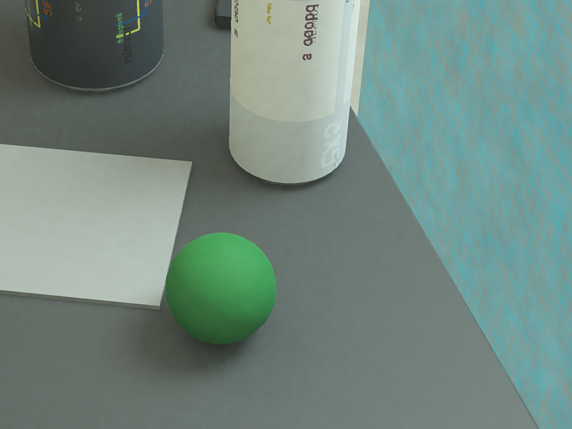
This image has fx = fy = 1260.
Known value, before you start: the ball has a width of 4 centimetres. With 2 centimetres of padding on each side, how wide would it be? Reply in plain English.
It works out to 8 centimetres.
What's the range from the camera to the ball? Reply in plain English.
The depth is 44 centimetres.
